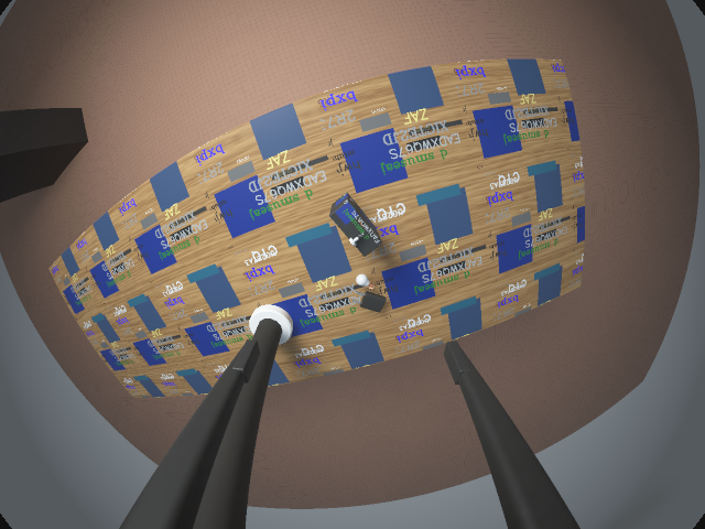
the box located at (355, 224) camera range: 0.361 m
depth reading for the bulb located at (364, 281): 0.474 m
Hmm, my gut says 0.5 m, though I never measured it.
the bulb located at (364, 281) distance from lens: 0.474 m
